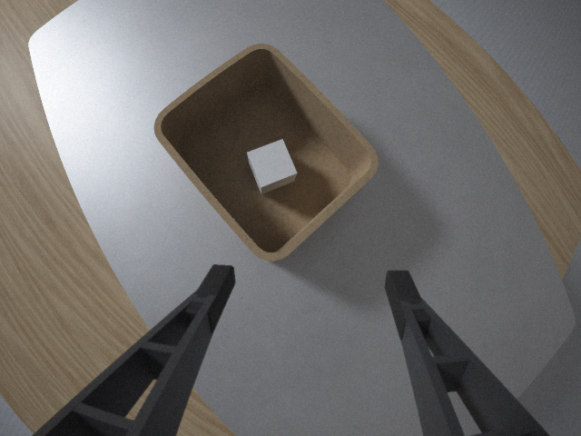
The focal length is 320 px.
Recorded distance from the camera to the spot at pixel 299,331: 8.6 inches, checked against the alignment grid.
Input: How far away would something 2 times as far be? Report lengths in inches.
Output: 17.2 inches
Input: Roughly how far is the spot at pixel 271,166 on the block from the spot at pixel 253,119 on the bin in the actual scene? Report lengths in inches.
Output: 2 inches
